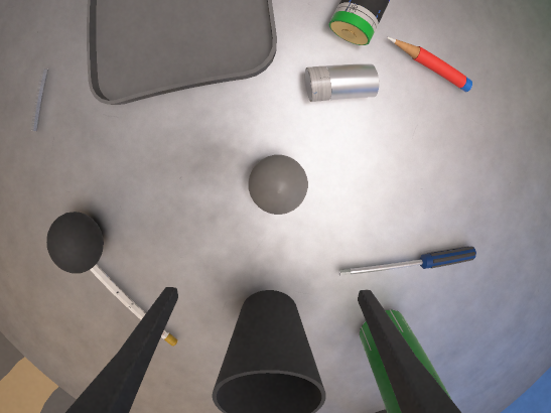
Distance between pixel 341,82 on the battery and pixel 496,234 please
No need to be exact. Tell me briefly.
~0.25 m

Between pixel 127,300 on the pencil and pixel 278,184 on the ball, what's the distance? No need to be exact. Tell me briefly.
~0.2 m

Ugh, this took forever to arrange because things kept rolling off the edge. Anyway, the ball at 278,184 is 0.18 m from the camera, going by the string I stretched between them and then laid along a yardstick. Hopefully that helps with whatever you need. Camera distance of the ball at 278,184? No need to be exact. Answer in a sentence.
That's given as 0.18 m.

